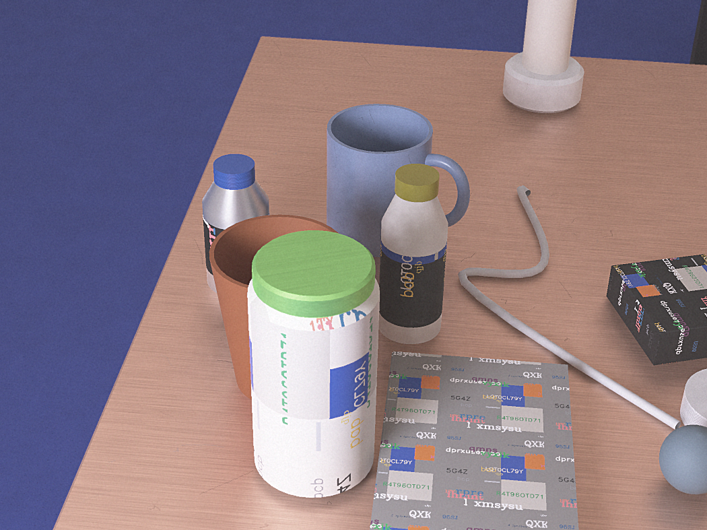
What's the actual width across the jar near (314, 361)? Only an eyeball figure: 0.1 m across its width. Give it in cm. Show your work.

Distance from the camera ≈ 70.0 cm
Edge pixels: (250, 363), (376, 363)
Apparent size = 376 - 250 = 126 px
Focal length ≈ 1210 px
Real size = distance from the camera · apparent size / focal length = 70.0 · 126 / 1210 = 7.3 cm
